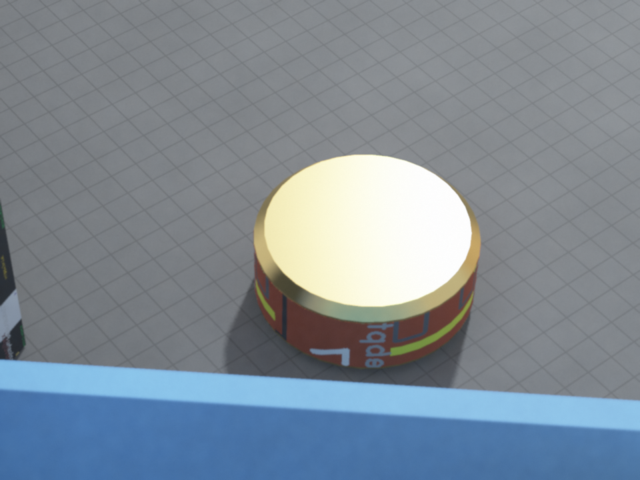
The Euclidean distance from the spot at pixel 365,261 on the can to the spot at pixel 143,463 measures 20.8 centimeters.
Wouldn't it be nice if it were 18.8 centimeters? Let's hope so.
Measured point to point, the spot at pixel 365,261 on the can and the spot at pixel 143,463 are 20.8 centimeters apart.
